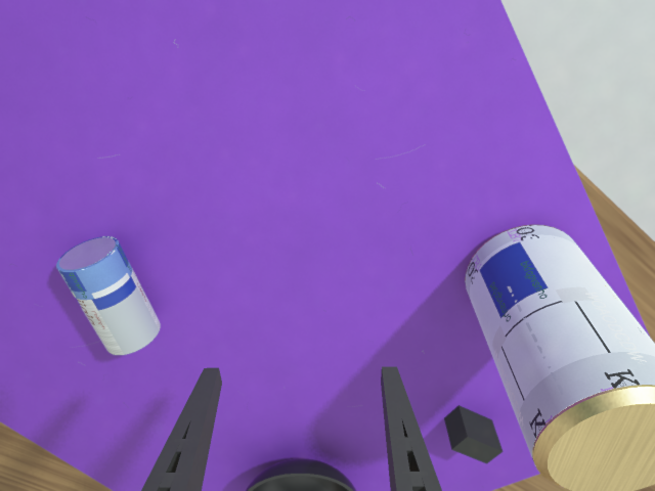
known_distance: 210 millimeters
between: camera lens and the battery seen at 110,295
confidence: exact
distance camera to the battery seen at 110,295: 210 millimeters
